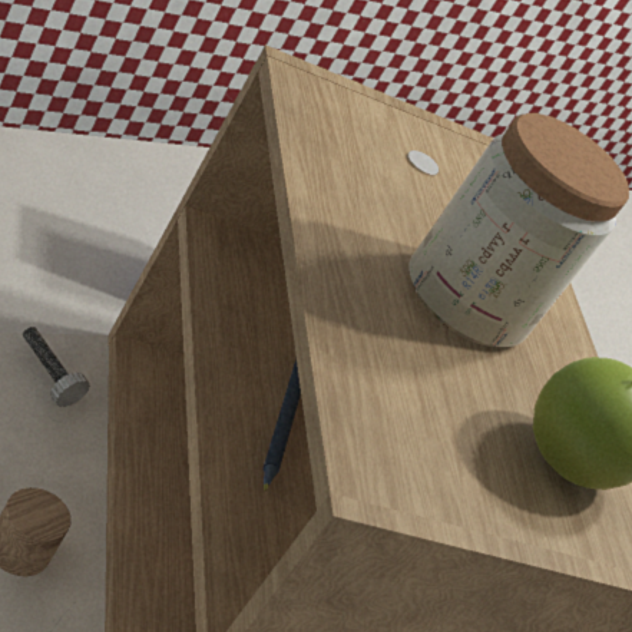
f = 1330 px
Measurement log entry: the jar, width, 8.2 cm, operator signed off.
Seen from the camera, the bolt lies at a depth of 97.8 cm.
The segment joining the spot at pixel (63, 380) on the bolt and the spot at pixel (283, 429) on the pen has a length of 21.9 cm.
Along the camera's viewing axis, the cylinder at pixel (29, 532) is 84.5 cm out.
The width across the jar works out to 8.2 cm.
